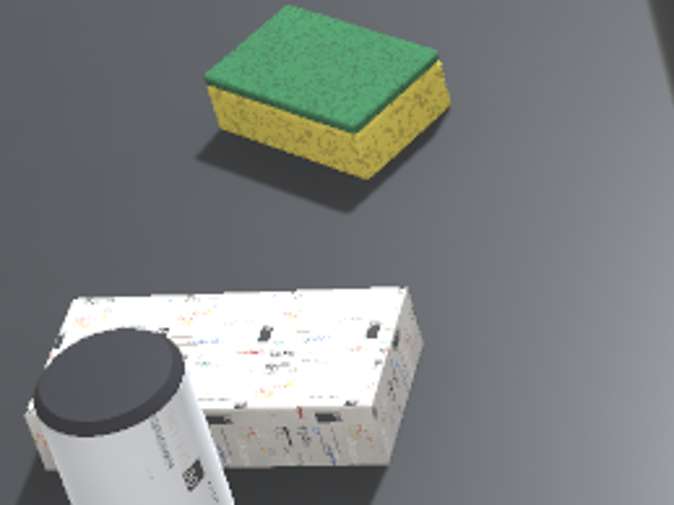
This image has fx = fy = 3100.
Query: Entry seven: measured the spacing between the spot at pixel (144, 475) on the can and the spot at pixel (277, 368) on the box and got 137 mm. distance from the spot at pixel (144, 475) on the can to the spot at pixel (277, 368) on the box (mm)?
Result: 137 mm
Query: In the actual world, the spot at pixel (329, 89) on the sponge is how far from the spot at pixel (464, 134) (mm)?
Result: 73 mm
